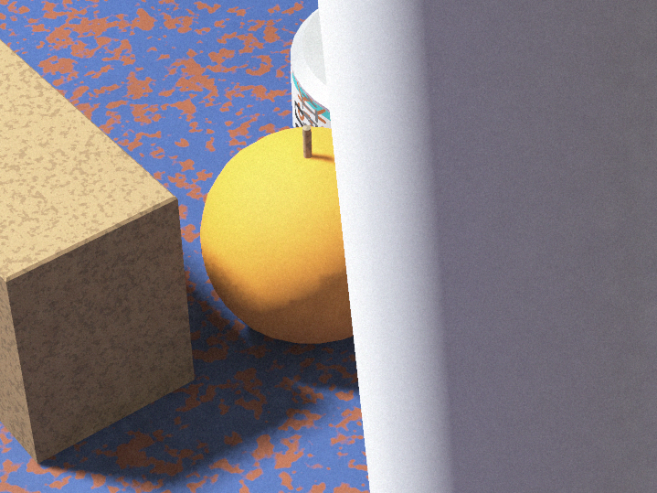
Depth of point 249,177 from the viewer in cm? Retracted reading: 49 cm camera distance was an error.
55 cm
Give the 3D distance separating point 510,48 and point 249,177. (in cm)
30 cm
